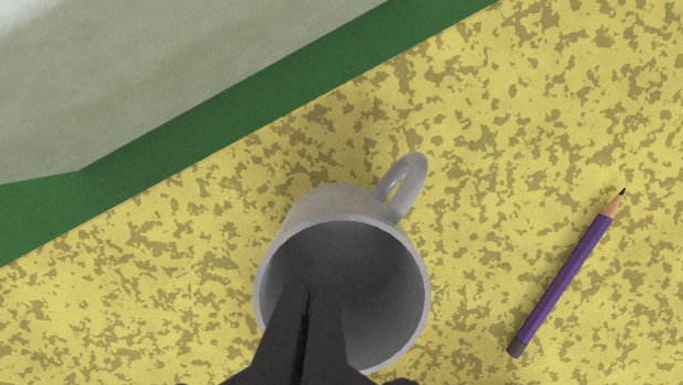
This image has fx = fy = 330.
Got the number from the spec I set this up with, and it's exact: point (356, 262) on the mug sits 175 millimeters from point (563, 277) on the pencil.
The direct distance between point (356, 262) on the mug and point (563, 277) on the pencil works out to 175 millimeters.
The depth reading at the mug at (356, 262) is 279 millimeters.
